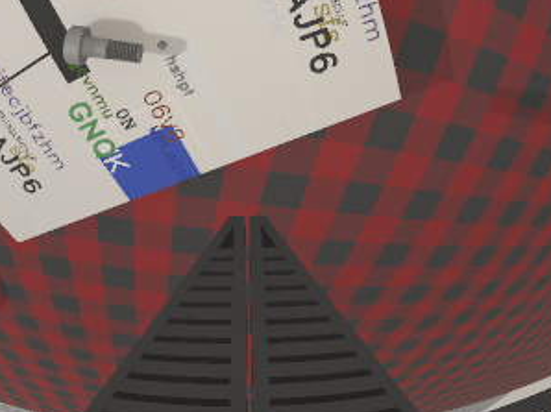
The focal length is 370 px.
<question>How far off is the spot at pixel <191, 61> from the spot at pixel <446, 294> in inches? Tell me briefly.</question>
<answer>Just about 12.7 in.</answer>
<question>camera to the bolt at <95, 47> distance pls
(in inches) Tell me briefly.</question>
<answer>Maybe 4.5 in.</answer>
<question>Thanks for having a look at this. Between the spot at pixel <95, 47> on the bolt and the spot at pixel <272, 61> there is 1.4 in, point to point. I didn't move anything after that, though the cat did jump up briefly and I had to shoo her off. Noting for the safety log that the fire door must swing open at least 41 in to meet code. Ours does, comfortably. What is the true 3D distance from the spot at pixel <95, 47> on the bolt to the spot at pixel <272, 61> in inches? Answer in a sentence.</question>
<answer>I'll go with the given 1.4 in.</answer>
